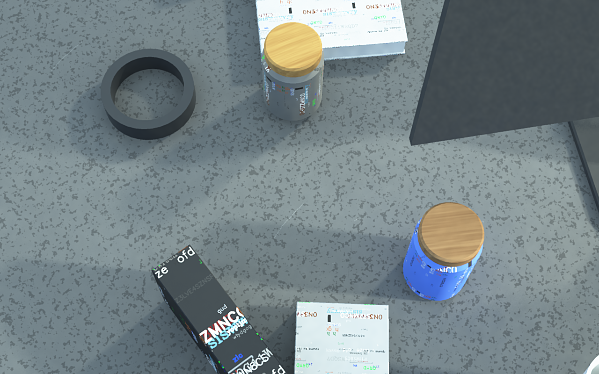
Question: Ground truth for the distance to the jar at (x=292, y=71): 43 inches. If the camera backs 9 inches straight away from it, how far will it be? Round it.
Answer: That comes to 52 inches.

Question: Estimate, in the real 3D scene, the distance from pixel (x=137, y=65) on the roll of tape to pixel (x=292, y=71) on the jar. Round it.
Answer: I get 10 inches.

